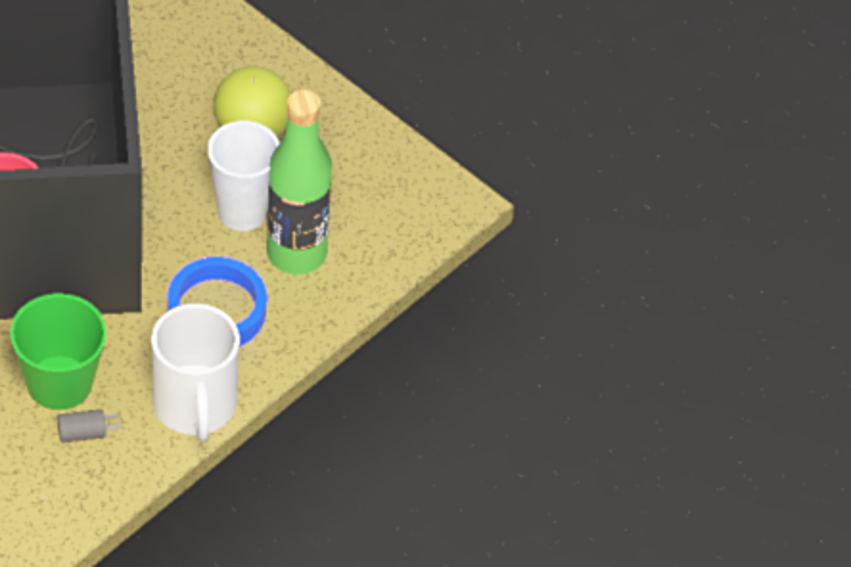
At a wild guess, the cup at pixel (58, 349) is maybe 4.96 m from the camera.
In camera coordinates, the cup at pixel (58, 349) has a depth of 4.44 m.
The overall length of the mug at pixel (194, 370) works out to 0.12 m.
